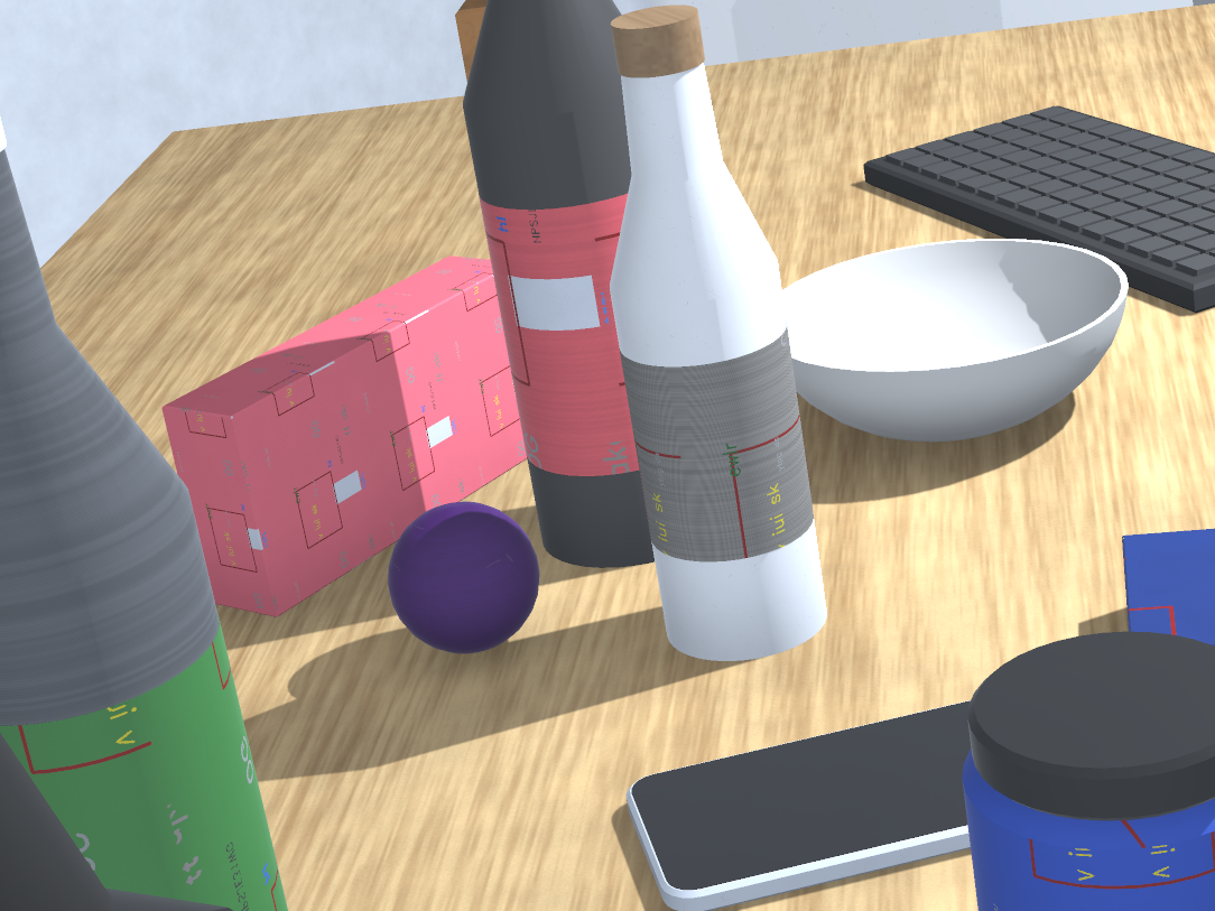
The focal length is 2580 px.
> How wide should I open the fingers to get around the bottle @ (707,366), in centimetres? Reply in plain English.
Somewhere near 5.9 cm.
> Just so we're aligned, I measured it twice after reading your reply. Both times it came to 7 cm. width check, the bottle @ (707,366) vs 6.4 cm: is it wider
yes
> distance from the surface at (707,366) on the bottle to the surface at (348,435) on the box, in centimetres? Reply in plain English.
25.2 cm
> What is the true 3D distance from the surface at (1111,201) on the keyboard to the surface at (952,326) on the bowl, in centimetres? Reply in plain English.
I get 20.5 cm.
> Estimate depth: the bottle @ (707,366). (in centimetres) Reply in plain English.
The camera is 105 cm from the bottle @ (707,366).
